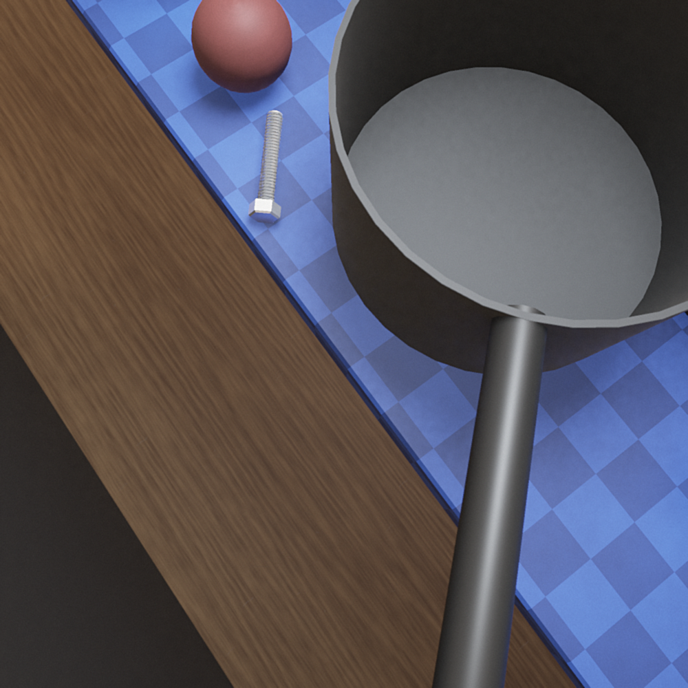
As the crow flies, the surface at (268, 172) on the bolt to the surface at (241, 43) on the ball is 2.7 inches.
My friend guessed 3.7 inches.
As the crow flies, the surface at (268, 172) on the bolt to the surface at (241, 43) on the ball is 2.7 inches.
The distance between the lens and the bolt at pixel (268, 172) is 14.5 inches.
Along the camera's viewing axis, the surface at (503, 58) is 15.4 inches out.
